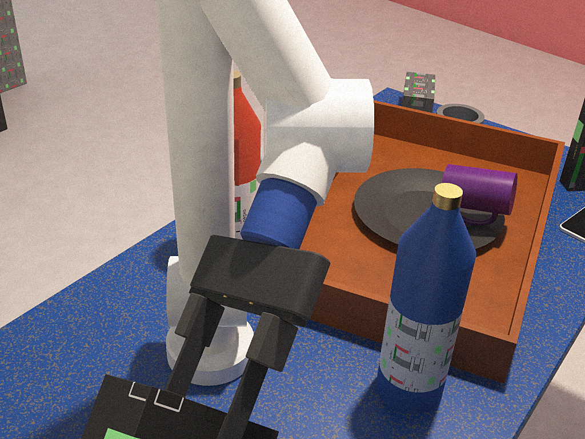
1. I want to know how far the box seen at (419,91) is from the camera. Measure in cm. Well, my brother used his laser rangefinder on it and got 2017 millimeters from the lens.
201.7 centimetres.
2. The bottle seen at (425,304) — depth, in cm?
Around 104.9 centimetres.
